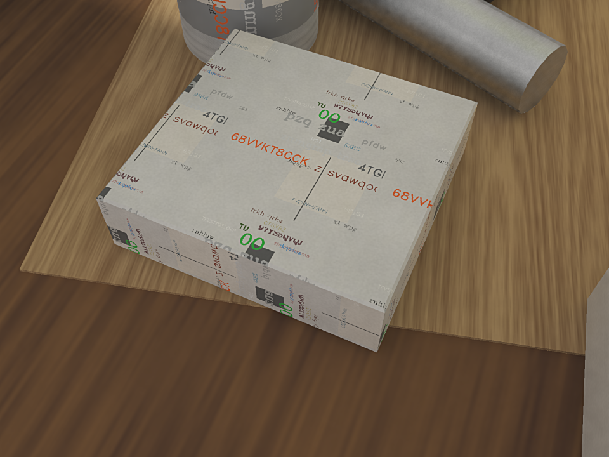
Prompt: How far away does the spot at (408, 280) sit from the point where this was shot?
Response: 203 mm

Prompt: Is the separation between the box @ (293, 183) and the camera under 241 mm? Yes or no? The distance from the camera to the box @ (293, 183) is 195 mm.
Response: Yes

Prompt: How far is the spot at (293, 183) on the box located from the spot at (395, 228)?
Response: 33 mm

